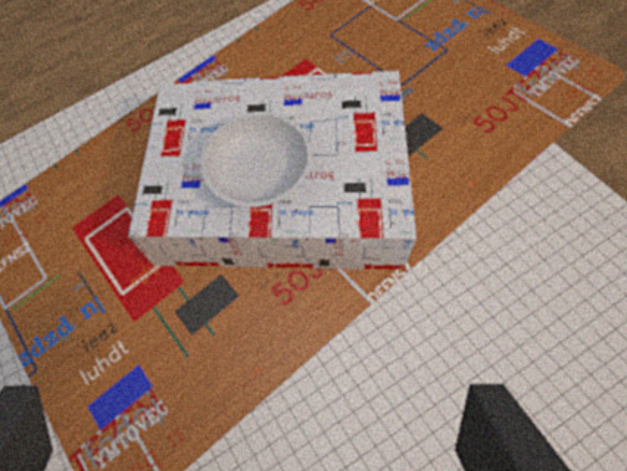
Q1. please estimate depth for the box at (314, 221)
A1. 32.2cm

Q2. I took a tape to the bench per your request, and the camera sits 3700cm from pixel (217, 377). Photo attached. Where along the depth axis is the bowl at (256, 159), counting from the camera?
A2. 33.8cm

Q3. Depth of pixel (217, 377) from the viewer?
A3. It looks closer to 34cm, so I'd double-check that 3700cm.

